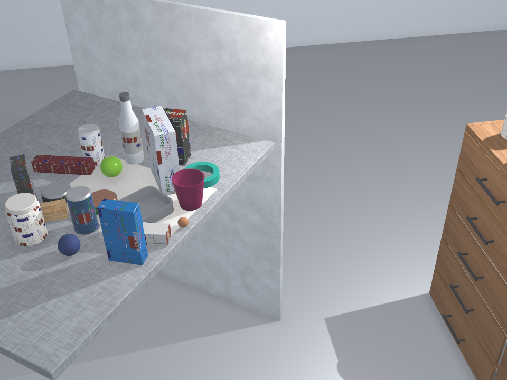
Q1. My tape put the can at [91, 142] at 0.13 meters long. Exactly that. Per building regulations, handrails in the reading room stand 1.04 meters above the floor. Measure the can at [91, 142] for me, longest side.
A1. 0.13 meters

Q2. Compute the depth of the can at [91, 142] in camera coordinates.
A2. Approx. 1.8 meters

